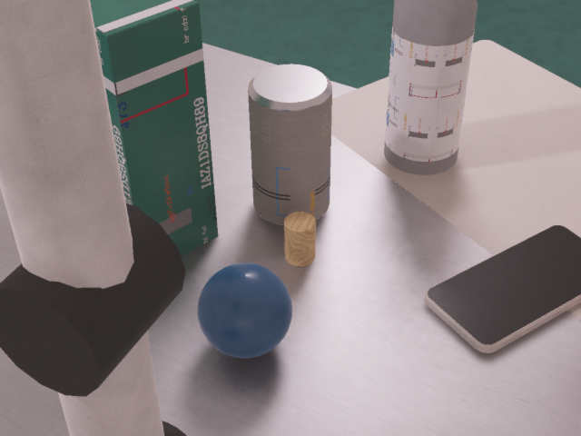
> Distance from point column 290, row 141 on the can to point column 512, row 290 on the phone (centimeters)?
About 20 centimetres apart.
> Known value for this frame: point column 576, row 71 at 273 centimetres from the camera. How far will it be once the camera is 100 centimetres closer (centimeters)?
It works out to 173 centimetres.
